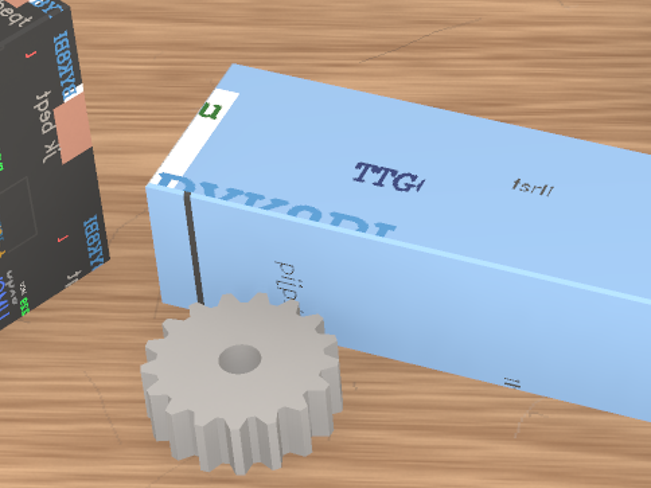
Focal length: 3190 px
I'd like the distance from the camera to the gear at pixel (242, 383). 731 millimetres
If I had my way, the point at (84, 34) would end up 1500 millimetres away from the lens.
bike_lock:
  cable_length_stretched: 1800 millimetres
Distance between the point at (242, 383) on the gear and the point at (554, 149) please 92 millimetres
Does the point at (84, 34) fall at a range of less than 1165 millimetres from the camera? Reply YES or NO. YES
